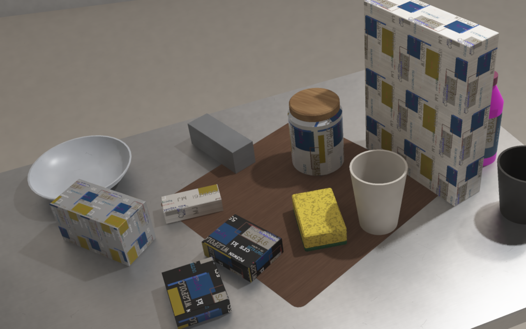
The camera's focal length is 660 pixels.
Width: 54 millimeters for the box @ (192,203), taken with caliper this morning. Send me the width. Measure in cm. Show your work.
Physical span ≈ 5.4 cm (from the question)
No estimate is needed, so the answer is 5.4 cm.
